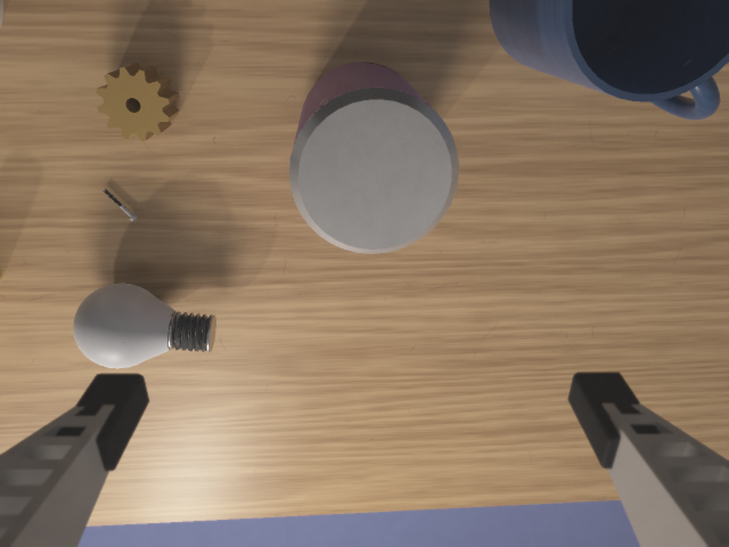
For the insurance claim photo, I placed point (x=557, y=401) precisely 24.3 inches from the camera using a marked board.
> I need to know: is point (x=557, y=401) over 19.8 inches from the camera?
Yes.
